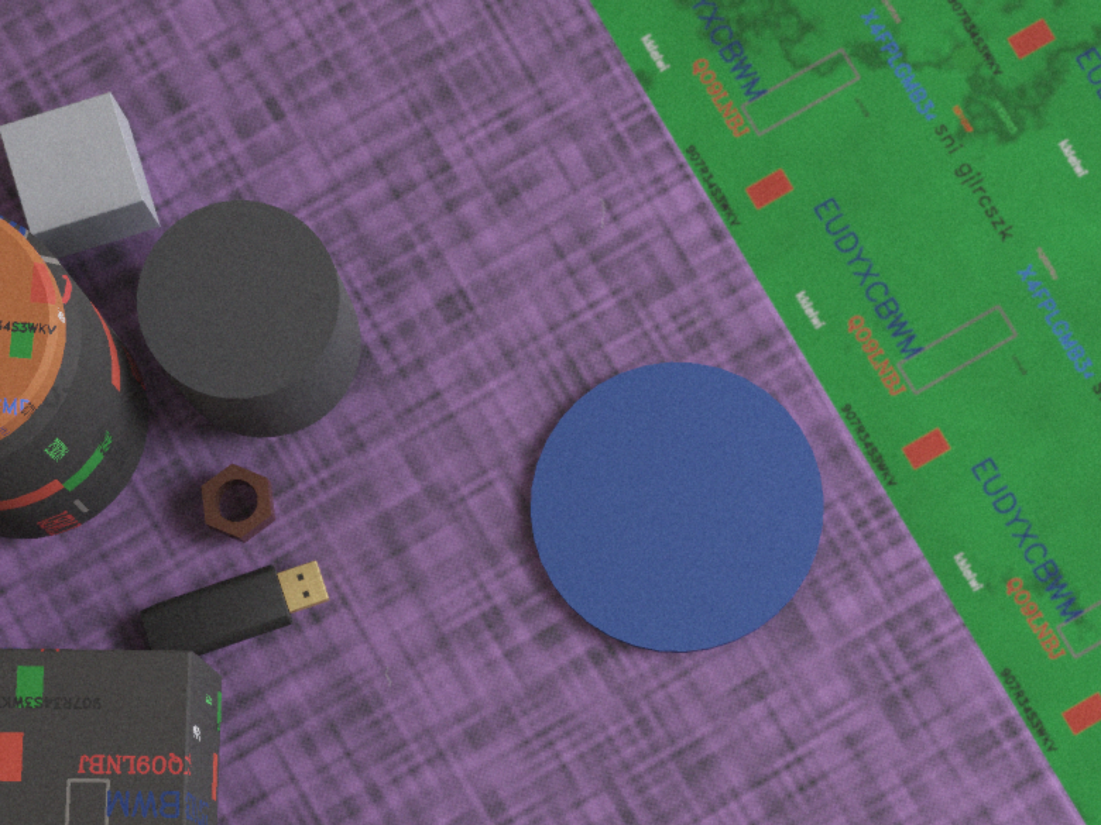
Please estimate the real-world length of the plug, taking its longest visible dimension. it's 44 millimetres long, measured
44 millimetres
